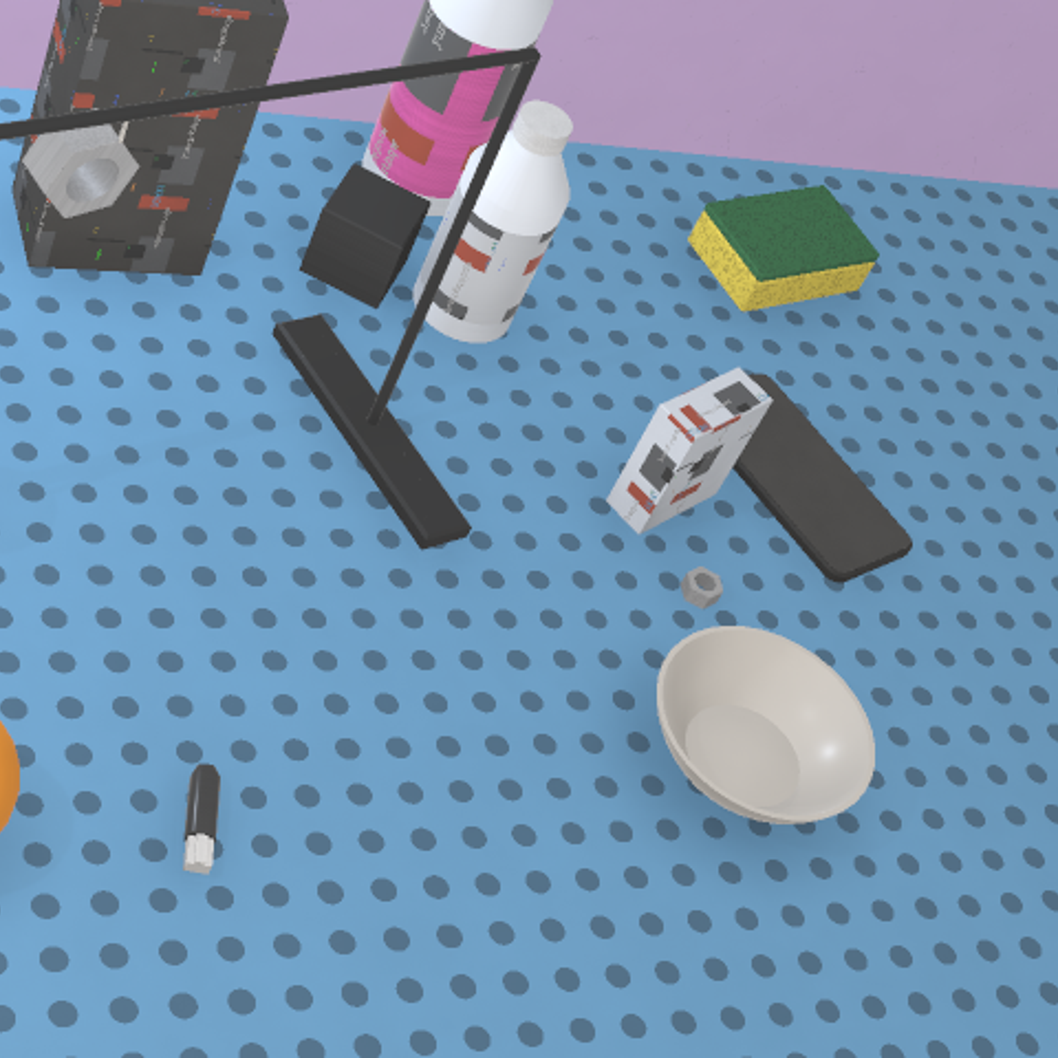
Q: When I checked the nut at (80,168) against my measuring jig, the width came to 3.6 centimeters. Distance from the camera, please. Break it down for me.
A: Actual size ~ 3.6 cm (as stated)
Endpoints: (45, 191), (117, 140)
Size in the image = sqrt((117 - 45)**2 + (191 - 140)**2) = 88 px
Focal length ~ 2390 px
Depth = focal length * actual size / size in the image = 2390 * 3.6 / 88 = 97.8 cm
